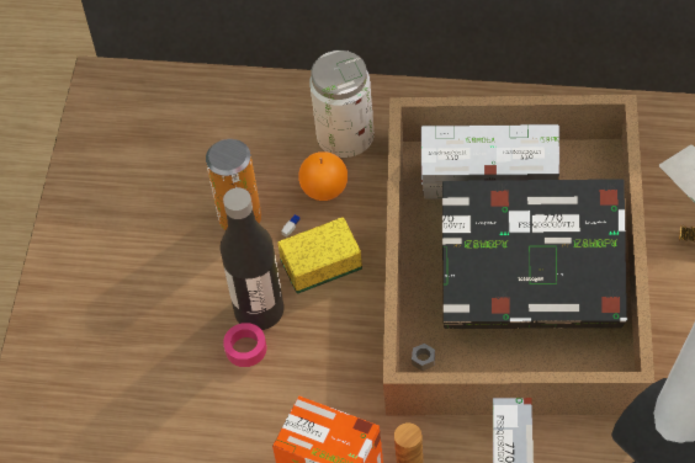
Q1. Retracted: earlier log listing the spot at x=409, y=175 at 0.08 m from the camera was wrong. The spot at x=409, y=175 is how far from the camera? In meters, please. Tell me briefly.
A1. The camera is separated from the spot at x=409, y=175 by 2.31 m.

